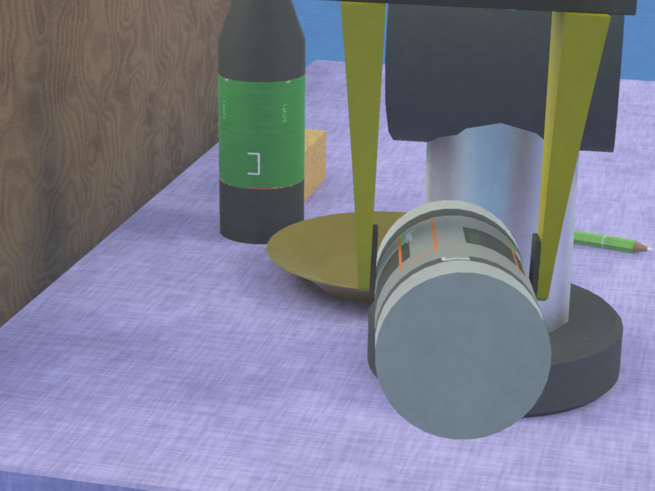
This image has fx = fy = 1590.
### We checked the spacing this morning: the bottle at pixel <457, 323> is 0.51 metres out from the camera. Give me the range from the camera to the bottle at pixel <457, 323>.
0.51 metres

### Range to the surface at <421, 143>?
1.371 metres

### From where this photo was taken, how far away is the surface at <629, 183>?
1.266 metres

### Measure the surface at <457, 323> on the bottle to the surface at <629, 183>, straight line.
0.784 metres

